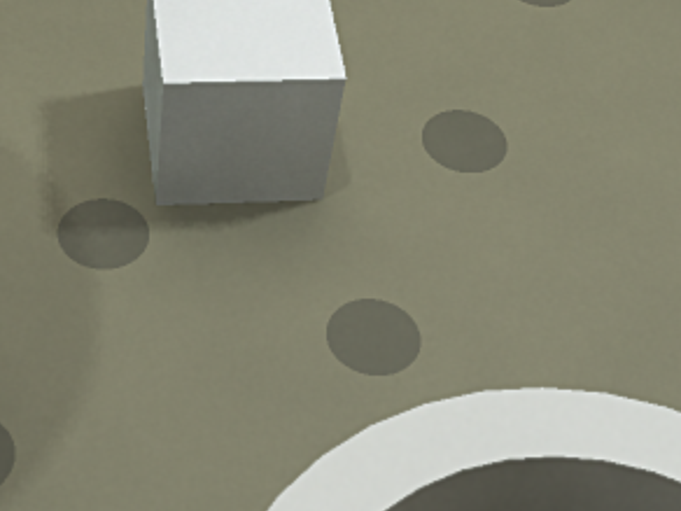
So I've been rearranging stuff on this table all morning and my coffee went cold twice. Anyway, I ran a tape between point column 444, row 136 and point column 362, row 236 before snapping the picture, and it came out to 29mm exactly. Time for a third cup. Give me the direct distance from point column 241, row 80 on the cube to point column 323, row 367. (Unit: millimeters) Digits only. 47
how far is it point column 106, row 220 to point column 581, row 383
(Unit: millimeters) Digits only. 82
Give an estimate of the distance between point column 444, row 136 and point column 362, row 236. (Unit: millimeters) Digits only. 29
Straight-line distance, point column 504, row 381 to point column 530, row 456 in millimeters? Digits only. 38
